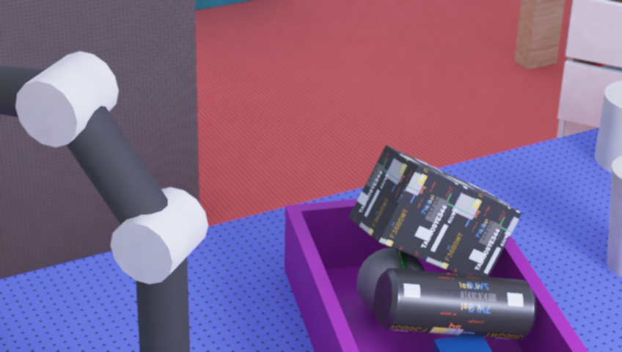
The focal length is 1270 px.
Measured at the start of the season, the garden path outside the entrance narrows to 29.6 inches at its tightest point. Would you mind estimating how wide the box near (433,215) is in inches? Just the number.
3.1
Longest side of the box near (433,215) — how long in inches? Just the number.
5.5
